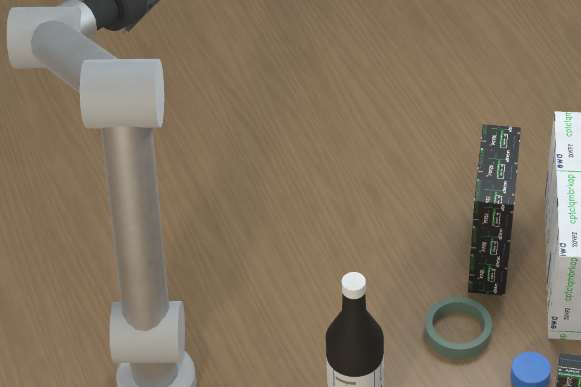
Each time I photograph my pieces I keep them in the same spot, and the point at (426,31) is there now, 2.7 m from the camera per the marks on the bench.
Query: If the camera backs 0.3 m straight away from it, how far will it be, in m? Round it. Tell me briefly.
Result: Going by the figure you gave, it's 3 m.
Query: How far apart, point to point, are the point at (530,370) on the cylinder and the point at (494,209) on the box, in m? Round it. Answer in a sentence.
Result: The Euclidean distance from the point at (530,370) on the cylinder to the point at (494,209) on the box measures 0.2 m.
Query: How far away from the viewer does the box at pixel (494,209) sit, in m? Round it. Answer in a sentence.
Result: The camera is separated from the box at pixel (494,209) by 2.2 m.
